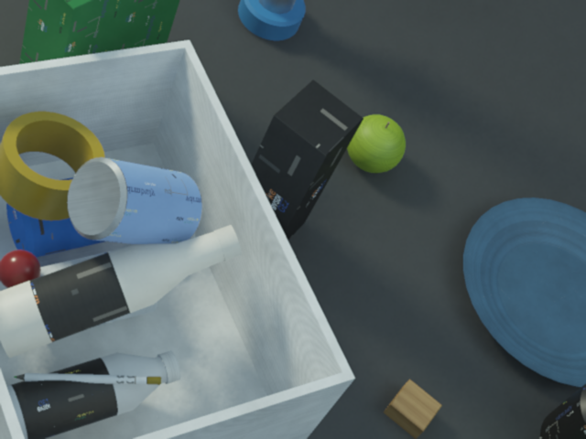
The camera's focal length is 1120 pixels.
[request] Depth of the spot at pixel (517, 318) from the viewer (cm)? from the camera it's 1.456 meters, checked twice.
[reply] 145.6 cm.
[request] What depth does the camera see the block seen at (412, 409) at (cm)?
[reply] ~130.9 cm.
